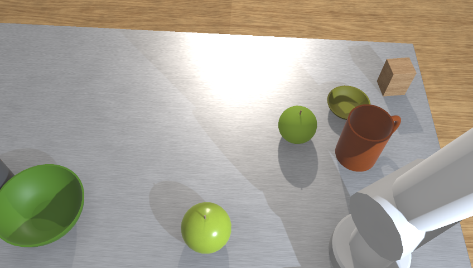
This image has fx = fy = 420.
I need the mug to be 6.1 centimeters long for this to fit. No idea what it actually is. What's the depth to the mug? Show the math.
Physical size ≈ 12.0 cm
Endpoints: (349, 169), (380, 107)
Apparent size = √((380 - 349)² + (169 - 107)²) = 69 px
Distance = focal length × physical size / apparent size = 420 × 12.0 / 69 = 73.0 cm
